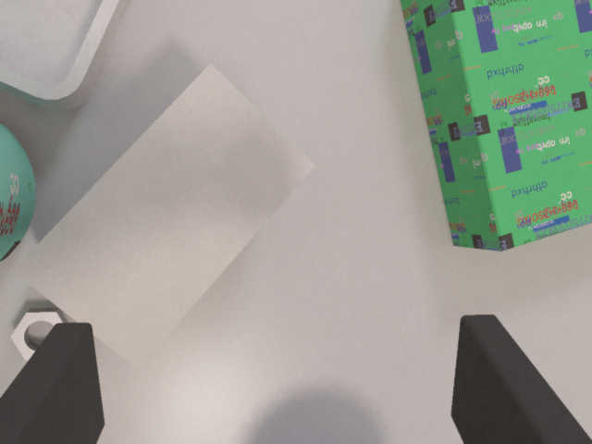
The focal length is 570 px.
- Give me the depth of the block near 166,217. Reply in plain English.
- Along the camera's viewing axis, the block near 166,217 is 19 cm out.
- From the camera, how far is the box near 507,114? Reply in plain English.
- The depth of the box near 507,114 is 25.3 cm.
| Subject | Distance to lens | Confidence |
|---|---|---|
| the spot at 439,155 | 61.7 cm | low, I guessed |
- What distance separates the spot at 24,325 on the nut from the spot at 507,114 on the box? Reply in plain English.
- The 3D distance between the spot at 24,325 on the nut and the spot at 507,114 on the box comes to 22.3 cm.
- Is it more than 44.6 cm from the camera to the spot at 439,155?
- no
